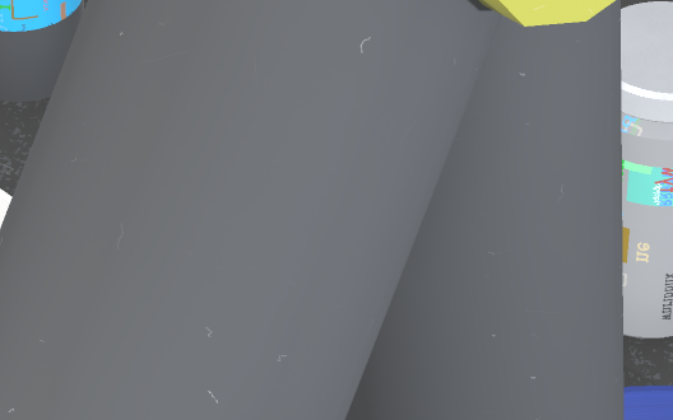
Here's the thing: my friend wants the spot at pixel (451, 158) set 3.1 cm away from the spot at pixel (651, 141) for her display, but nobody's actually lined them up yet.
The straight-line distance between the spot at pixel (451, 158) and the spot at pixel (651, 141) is 63.5 cm.
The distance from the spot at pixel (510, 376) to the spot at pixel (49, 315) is 16.5 cm.
